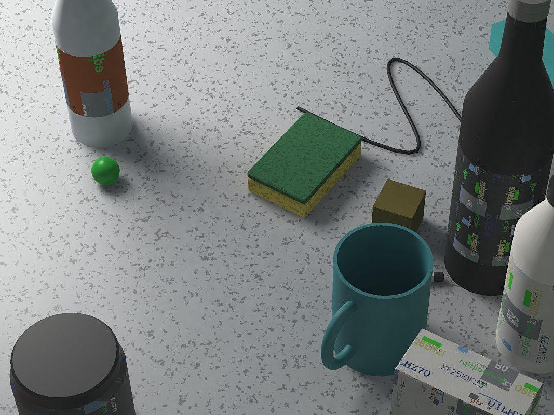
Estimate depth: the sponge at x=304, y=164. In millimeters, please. 1196mm
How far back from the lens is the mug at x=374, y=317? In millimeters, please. 1008mm
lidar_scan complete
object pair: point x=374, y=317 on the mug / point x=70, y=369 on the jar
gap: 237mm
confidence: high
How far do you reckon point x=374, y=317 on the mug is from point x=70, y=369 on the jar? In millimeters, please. 237mm
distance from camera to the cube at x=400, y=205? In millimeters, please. 1145mm
